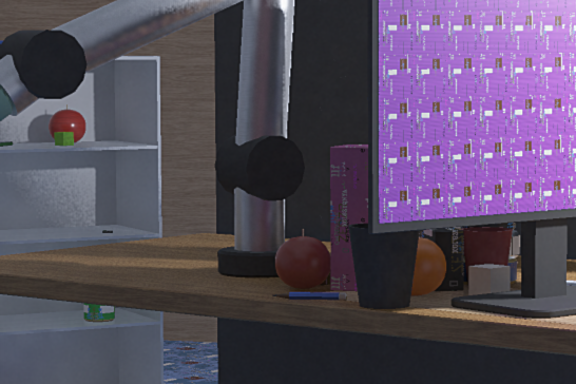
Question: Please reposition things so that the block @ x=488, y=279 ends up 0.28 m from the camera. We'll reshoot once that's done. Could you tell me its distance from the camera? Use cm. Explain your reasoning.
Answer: Actual span ~ 5.2 cm
Endpoints: (469, 279), (510, 279)
Span in pixels = 510 - 469 = 41 px
Focal length ~ 2040 px
Depth = focal length * actual span / span in pixels = 2040 * 5.2 / 41 = 258.7 cm
